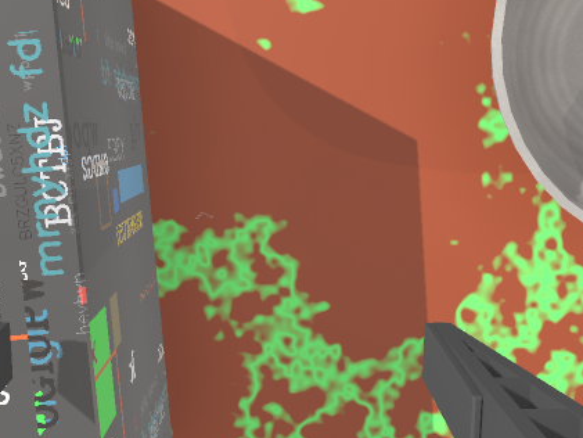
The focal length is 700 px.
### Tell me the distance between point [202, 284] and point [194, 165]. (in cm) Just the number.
4.6

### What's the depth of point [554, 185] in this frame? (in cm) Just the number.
22.4

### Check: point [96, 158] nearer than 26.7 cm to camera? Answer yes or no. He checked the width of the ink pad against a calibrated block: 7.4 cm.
Yes.

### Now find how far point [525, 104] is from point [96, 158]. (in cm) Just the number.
15

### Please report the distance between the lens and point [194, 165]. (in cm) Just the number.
26.7

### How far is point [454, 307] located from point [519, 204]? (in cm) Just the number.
4.6

